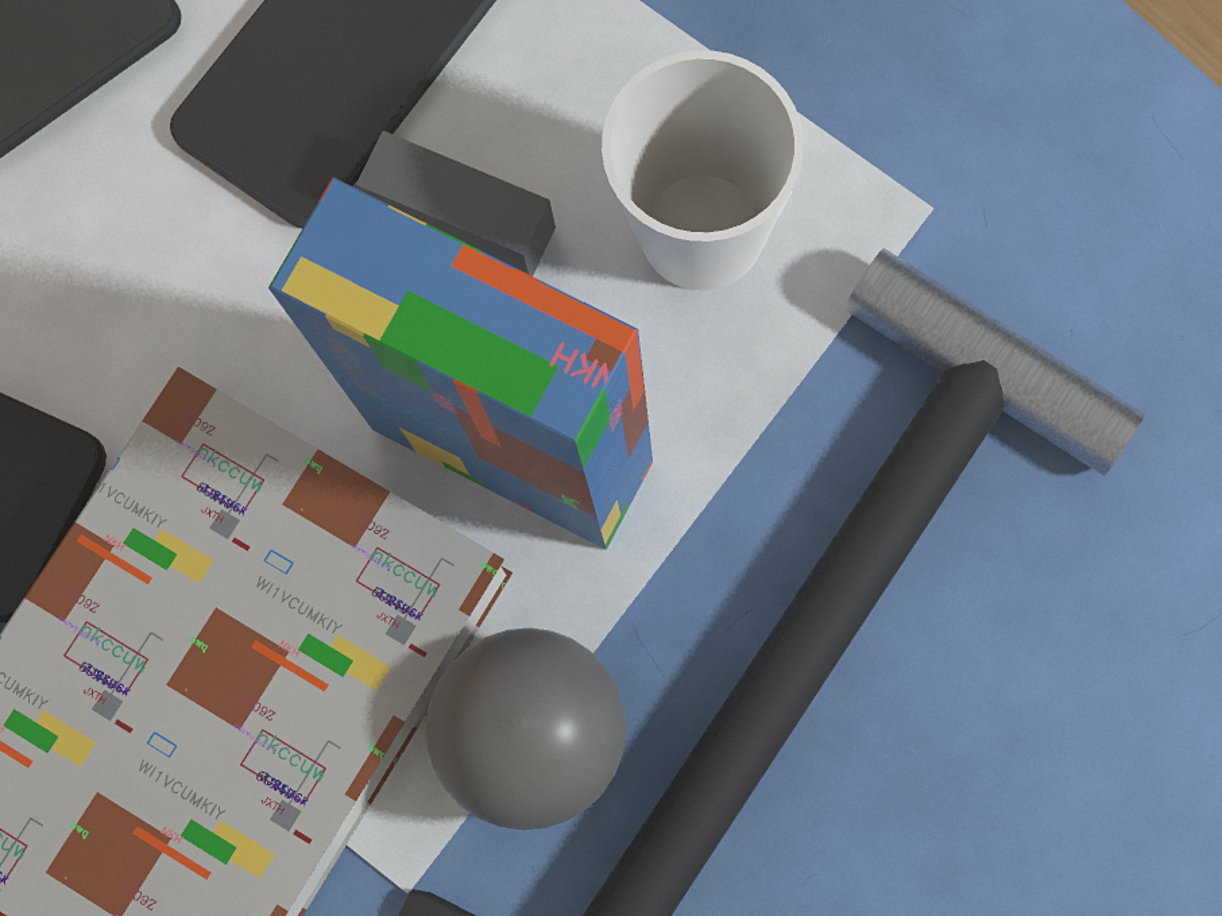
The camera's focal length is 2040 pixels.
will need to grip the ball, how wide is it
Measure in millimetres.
65

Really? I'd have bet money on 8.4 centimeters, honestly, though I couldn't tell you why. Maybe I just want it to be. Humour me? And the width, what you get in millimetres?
65

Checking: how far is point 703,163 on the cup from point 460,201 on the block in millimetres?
91

